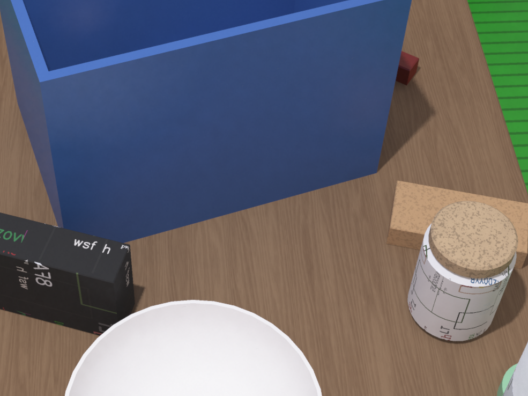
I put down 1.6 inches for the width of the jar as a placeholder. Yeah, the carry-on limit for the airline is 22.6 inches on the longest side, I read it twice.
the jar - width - 2.8 inches
